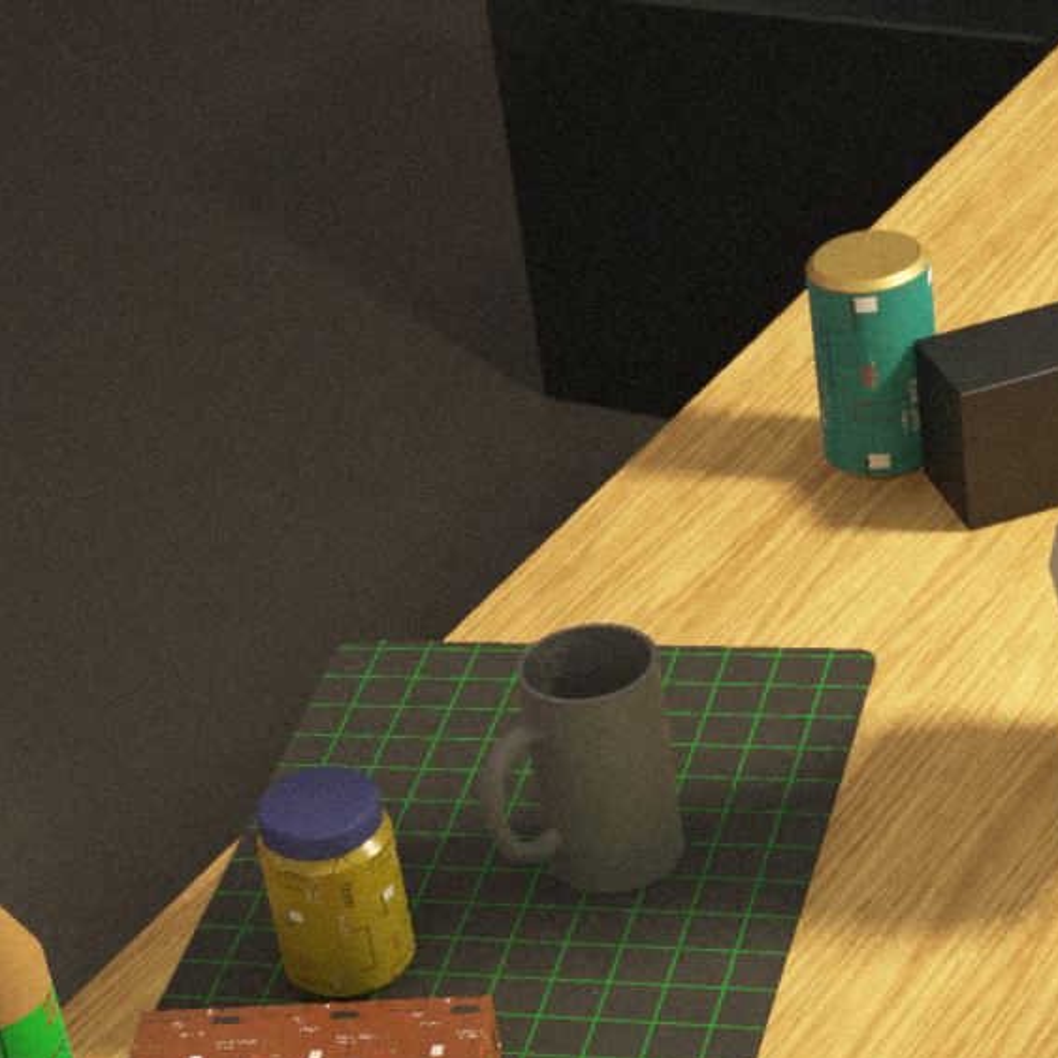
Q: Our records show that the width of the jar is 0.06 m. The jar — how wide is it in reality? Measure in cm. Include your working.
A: Real size = 6.0 cm (given)
No estimate is needed, so the answer is 6.0 cm.
